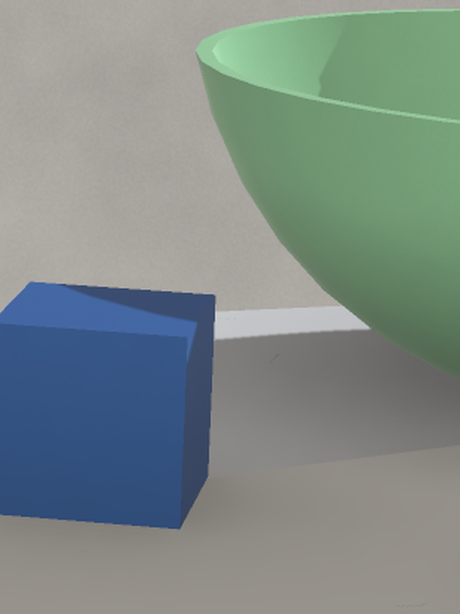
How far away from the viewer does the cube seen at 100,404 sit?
44.2 cm
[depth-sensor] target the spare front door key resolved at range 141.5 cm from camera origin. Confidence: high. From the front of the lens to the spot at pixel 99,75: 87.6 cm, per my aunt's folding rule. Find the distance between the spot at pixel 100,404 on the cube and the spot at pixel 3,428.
1.6 cm
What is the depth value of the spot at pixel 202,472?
49.6 cm
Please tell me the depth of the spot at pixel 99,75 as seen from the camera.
87.6 cm
